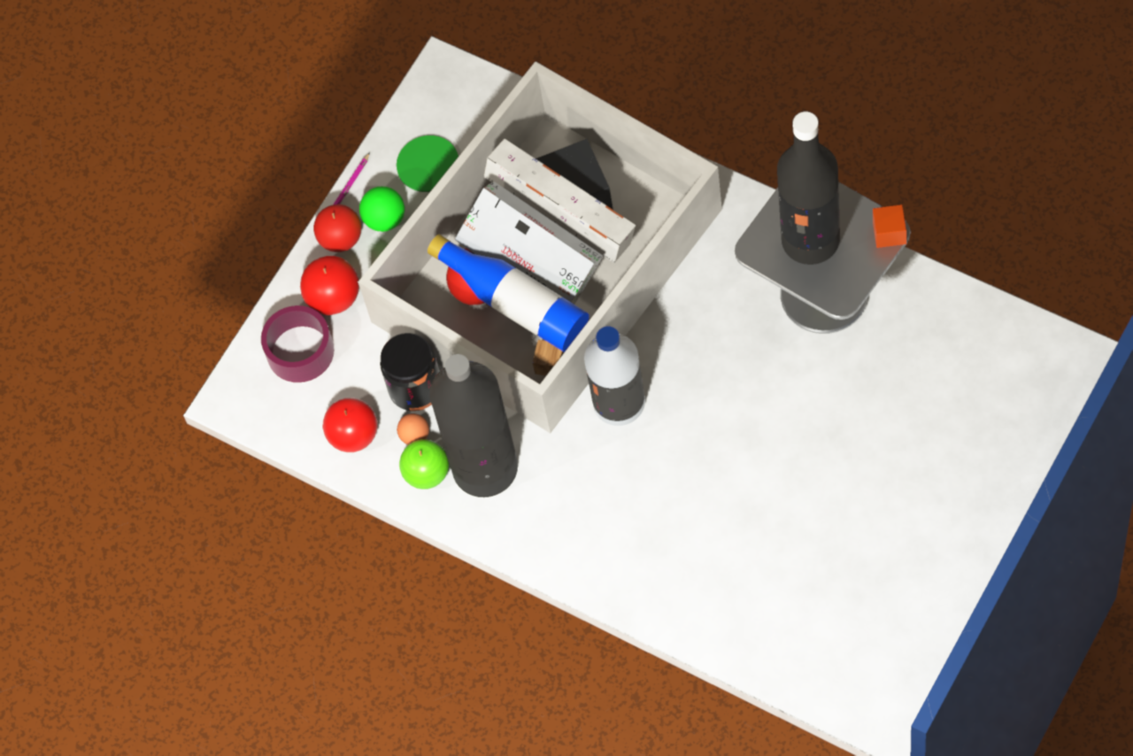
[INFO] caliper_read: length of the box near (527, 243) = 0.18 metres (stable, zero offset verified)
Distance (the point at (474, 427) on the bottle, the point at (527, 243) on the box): 0.32 metres
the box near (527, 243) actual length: 0.18 metres
